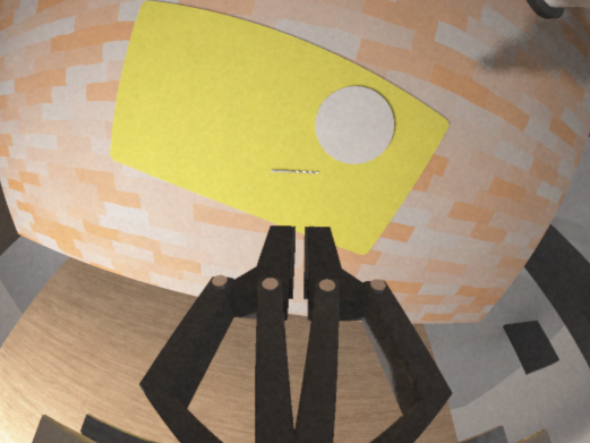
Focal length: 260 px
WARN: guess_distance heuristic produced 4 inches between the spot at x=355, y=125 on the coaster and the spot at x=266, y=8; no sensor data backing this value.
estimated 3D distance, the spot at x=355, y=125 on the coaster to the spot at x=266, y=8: 7 inches
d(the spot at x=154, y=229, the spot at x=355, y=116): 13 inches
